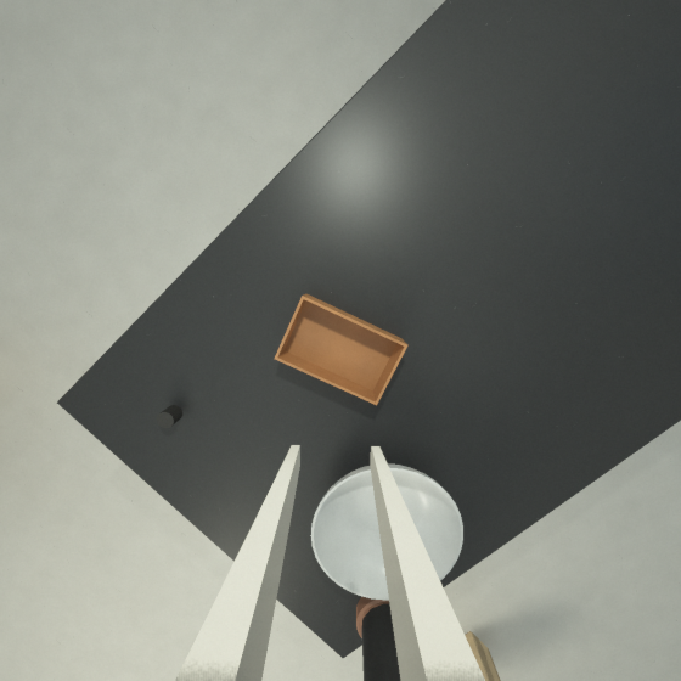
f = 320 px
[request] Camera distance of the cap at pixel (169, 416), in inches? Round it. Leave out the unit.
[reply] 15
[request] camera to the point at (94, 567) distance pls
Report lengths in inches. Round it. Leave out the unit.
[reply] 49
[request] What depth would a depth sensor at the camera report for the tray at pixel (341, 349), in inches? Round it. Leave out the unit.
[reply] 15
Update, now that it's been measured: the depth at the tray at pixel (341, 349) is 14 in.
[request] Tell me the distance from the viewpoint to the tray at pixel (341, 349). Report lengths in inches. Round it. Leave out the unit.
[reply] 14
